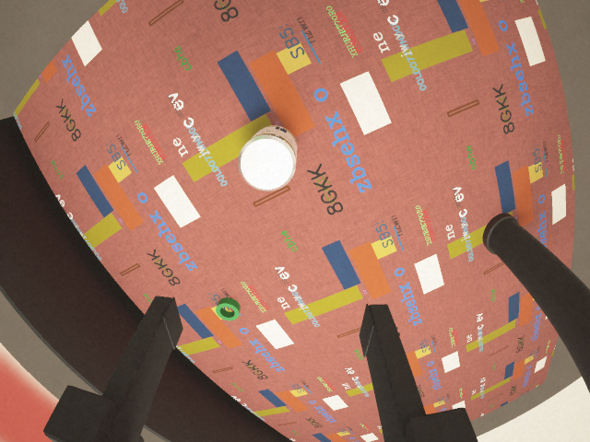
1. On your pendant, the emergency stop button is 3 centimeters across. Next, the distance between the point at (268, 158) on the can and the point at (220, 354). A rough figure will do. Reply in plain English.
The direct distance between the point at (268, 158) on the can and the point at (220, 354) works out to 55 centimeters.
